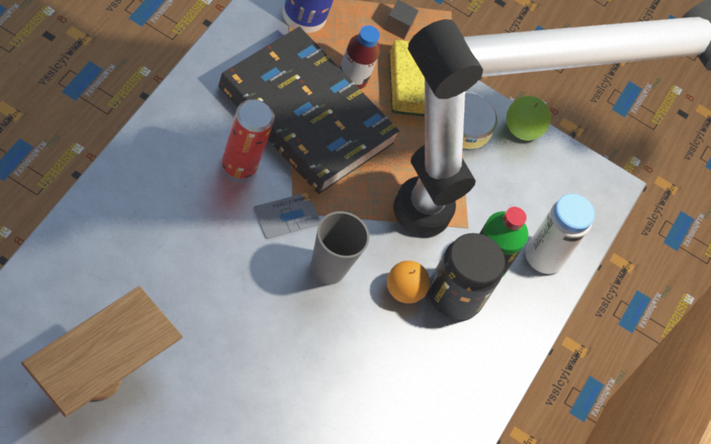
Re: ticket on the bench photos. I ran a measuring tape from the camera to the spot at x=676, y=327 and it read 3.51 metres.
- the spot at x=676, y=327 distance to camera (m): 3.51
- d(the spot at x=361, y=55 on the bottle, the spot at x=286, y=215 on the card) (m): 0.35
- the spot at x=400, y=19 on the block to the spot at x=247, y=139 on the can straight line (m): 0.51
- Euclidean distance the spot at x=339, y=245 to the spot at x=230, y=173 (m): 0.25
